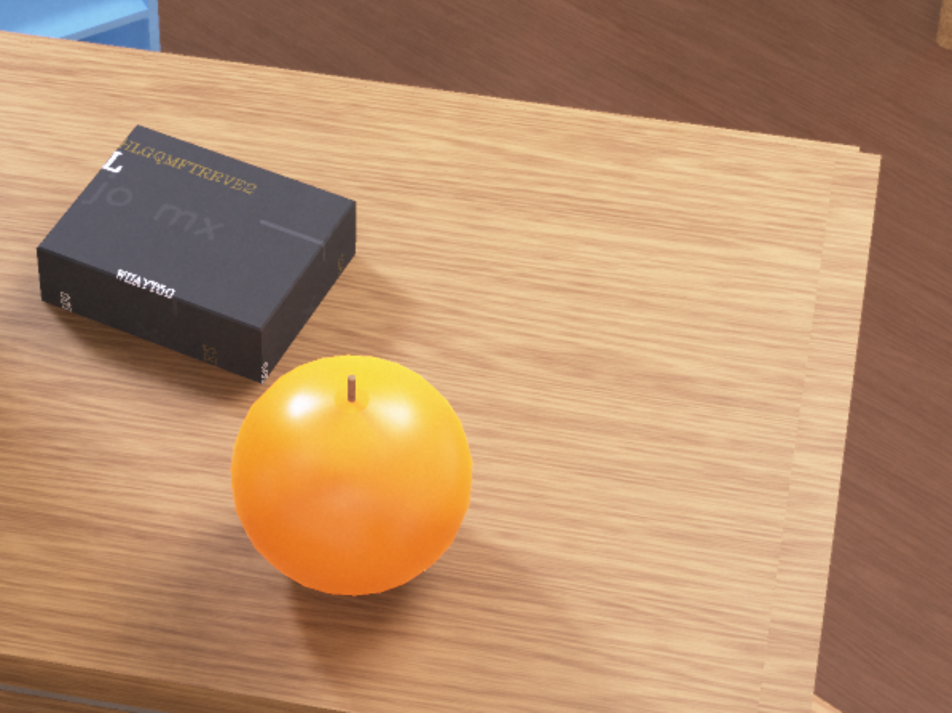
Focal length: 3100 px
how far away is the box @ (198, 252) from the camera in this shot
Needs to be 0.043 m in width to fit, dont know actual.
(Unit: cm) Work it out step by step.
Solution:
True size ≈ 9.4 cm
Opposite edges: (74, 204), (323, 298)
Size in the image = √((323 - 74)² + (298 - 204)²) = 266 px
Depth = focal length × true size / size in the image = 3100 × 9.4 / 266 = 109.5 cm
